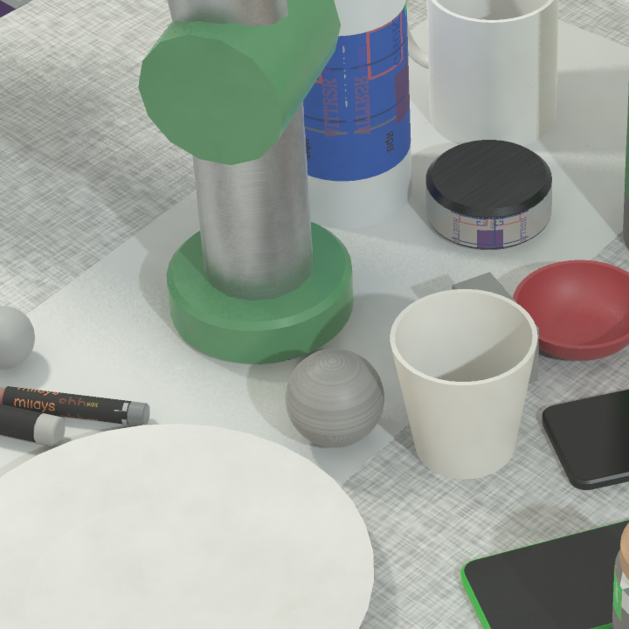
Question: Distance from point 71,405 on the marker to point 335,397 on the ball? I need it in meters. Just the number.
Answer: 0.17

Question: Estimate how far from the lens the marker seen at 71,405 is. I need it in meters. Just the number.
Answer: 1.48

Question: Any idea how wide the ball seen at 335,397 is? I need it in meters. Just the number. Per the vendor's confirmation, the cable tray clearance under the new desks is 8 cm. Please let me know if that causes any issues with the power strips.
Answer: 0.06

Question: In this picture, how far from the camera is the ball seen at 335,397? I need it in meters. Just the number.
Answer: 1.42

